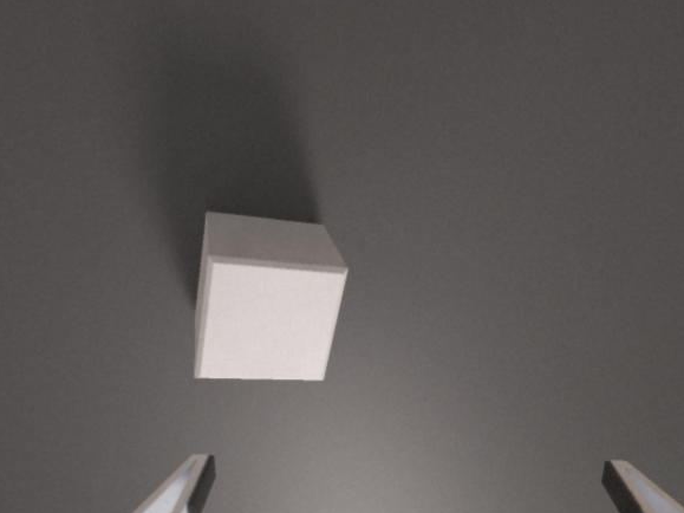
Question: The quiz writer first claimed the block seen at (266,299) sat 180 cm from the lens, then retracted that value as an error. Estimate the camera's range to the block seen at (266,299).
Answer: 14.1 cm

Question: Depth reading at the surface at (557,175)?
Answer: 18.8 cm

